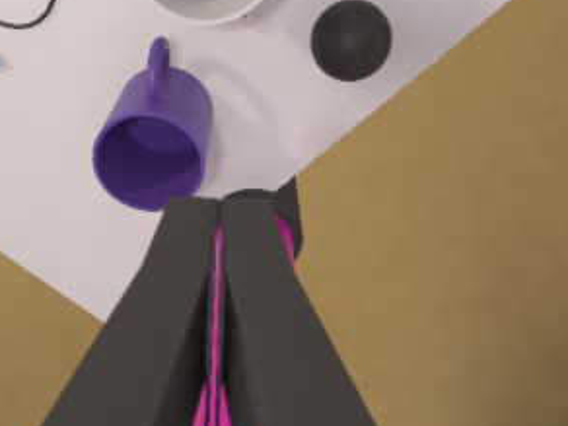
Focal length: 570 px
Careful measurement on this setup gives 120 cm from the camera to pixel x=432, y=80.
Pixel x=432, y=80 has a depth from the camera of 120 cm.
